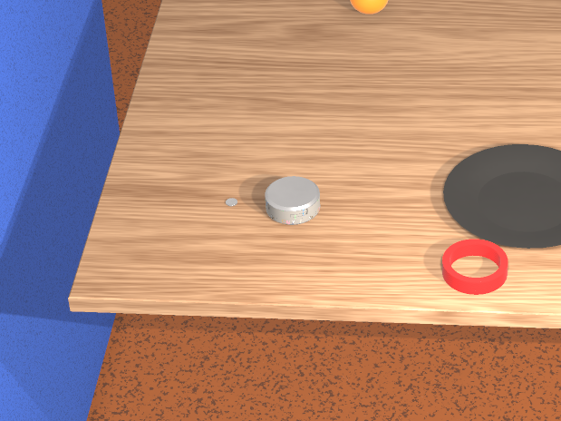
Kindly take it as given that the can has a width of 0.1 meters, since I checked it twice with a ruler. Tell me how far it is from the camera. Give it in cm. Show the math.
Real size ≈ 10.0 cm (your figure)
Edges: (265, 200), (319, 200)
Size in the image = 319 − 265 = 54 px
Focal length ≈ 1560 px
Depth = focal length × real size ÷ size in the image = 1560 × 10.0 ÷ 54 = 288.9 cm
